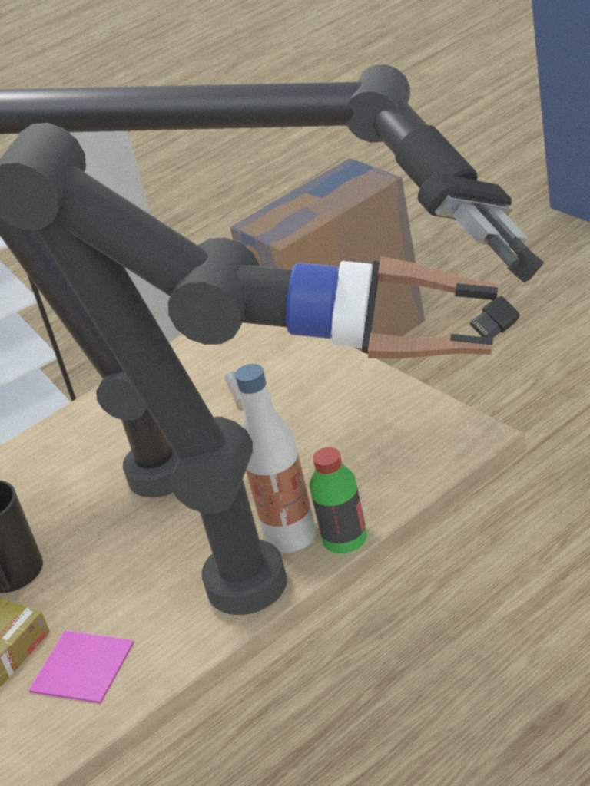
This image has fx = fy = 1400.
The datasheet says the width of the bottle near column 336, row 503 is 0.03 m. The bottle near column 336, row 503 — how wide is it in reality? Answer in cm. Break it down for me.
Real size = 3.0 cm (your figure)
There's nothing to calculate: the width is 3.0 cm.
